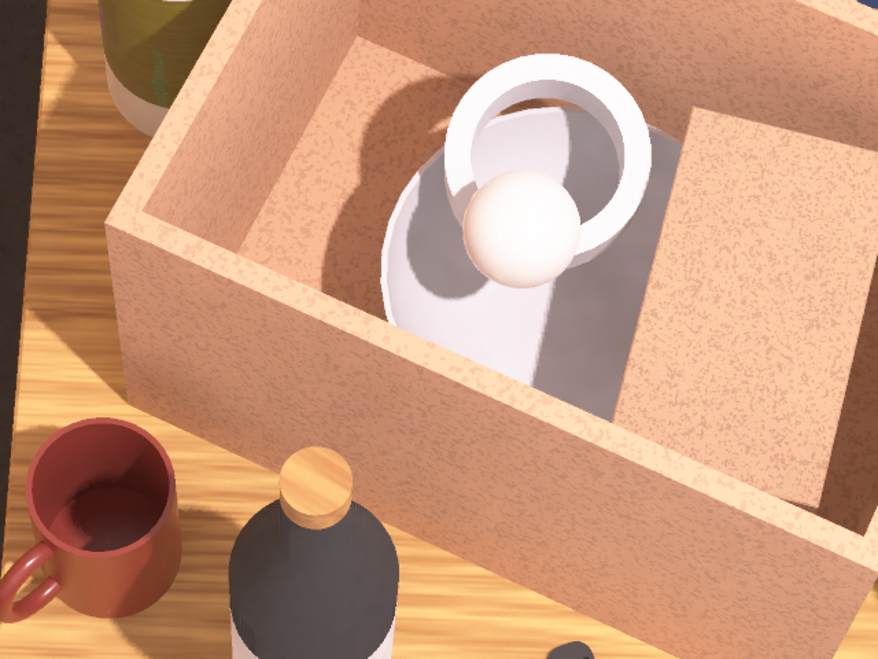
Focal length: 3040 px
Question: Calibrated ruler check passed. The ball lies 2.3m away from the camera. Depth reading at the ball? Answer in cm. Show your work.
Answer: Distance ~ 230.0 cm (your figure)
No estimate is needed, so the answer is 230.0 cm.
